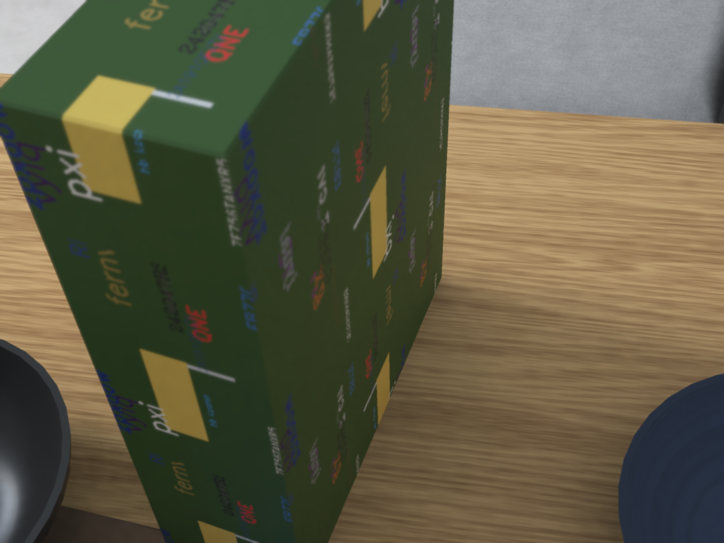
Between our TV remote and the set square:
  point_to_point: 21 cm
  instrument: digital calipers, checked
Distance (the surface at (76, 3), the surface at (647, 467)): 203 cm
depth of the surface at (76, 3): 214 cm
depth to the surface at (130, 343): 27 cm
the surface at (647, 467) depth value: 37 cm
